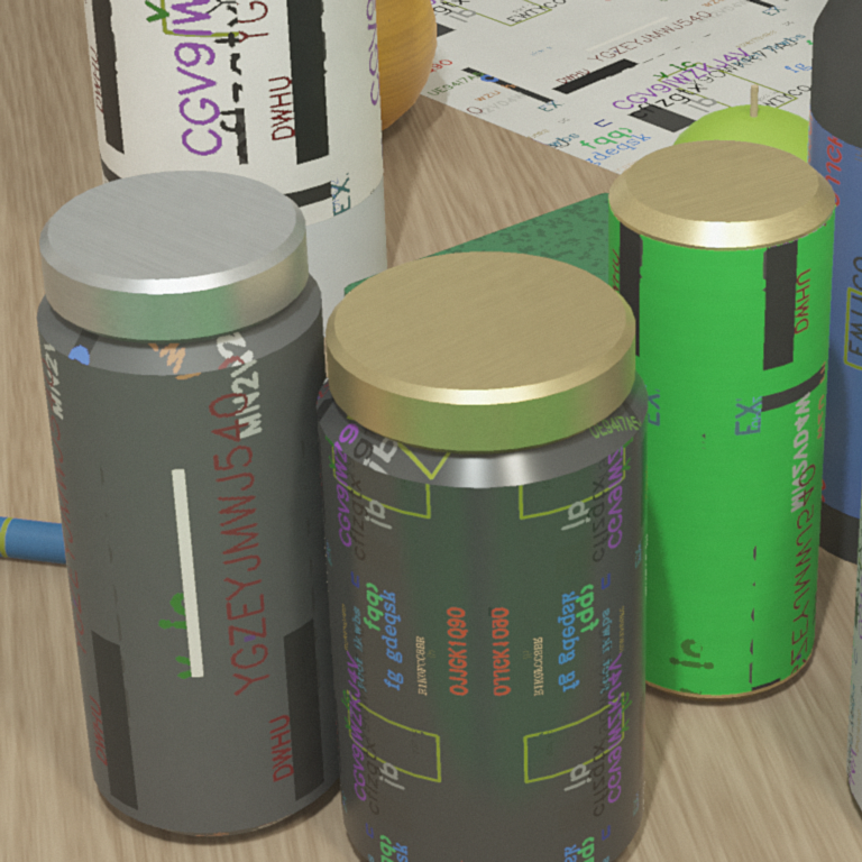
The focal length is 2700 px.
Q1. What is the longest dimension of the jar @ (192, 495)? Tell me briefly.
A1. Along its longest axis, the jar @ (192, 495) measures 15.4cm.

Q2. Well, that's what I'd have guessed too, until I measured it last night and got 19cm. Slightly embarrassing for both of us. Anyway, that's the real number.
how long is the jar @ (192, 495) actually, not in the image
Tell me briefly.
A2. The longest visible dimension of the jar @ (192, 495) is 19cm.

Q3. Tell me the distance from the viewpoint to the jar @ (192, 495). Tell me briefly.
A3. The jar @ (192, 495) is at a depth of 71.6cm.

